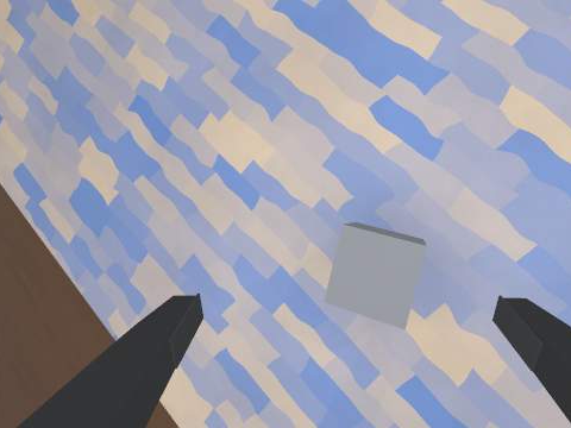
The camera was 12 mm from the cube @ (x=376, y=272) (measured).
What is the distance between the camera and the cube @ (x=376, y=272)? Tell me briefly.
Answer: That 12 mm doesn't fit this picture. I'd estimate 12.3cm.
